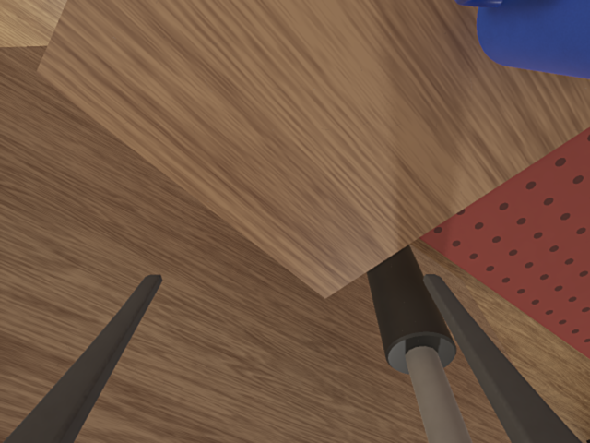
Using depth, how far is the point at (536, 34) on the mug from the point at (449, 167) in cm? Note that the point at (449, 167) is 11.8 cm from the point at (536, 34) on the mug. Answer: 11.8 cm, going by the figure you gave.
